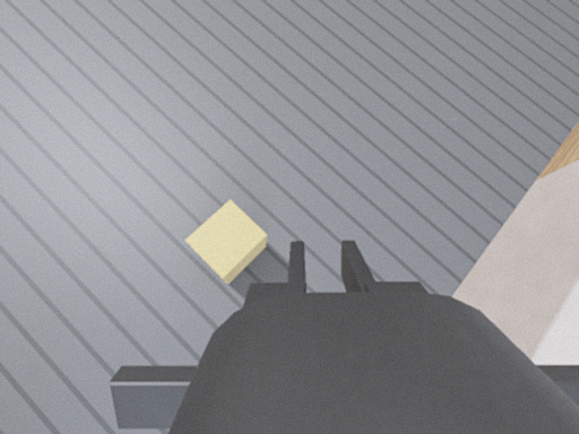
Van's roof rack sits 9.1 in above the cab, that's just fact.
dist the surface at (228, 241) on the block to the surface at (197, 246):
0.9 in
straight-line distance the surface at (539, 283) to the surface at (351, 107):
30.5 in
